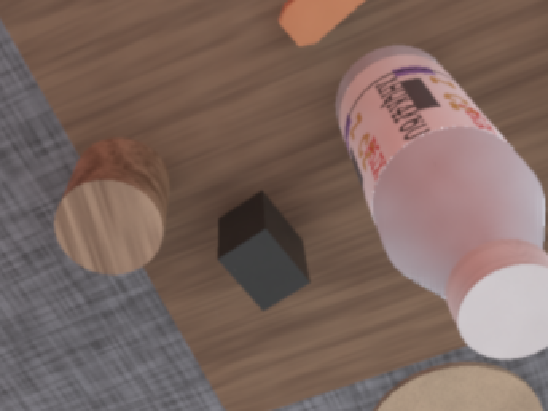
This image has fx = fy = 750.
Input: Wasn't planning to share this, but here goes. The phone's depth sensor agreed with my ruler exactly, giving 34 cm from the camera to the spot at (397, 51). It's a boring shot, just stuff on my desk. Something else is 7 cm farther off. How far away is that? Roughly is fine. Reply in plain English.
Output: That comes to 41 cm.
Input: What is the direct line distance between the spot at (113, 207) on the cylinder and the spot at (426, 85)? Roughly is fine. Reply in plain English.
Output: The straight-line distance between the spot at (113, 207) on the cylinder and the spot at (426, 85) is 14 cm.
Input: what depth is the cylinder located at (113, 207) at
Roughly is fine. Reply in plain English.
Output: Relative to the camera, the cylinder located at (113, 207) sits at a depth of 32 cm.
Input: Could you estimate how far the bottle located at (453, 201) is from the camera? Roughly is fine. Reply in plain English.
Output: The depth at the bottle located at (453, 201) is 23 cm.
